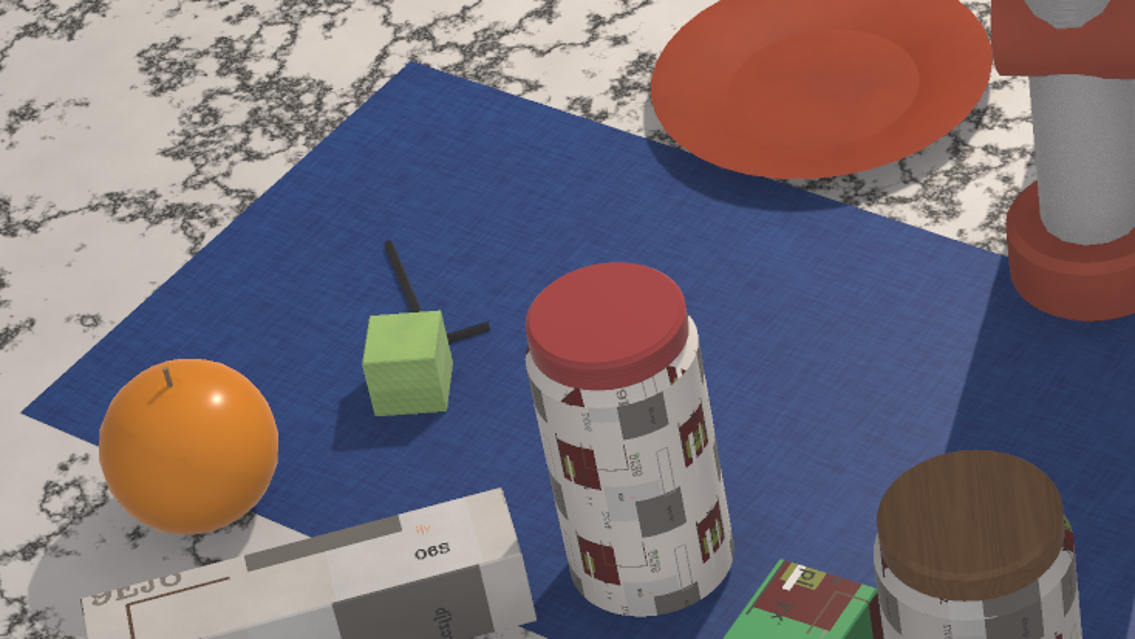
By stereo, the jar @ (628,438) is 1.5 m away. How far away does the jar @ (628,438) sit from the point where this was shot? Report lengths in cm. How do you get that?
Depth = 150.0 cm (your figure)
No estimate is needed, so the answer is 150.0 cm.
